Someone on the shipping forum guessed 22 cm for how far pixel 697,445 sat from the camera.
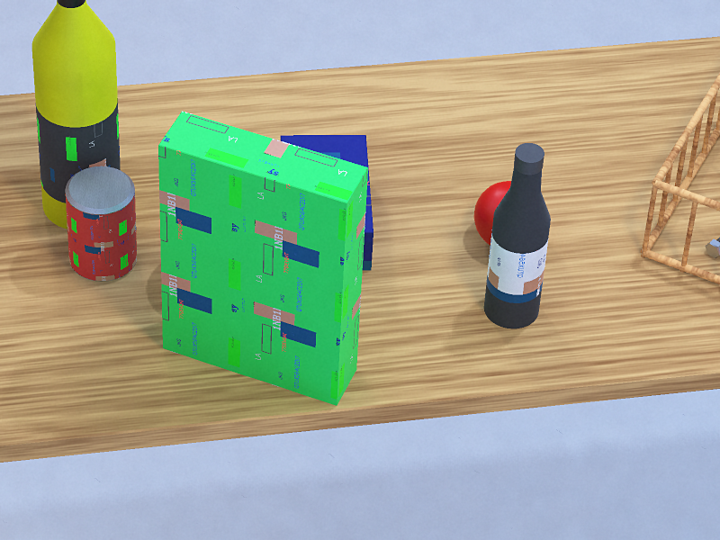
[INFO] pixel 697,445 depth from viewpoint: 386 cm
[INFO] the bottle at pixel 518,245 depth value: 267 cm
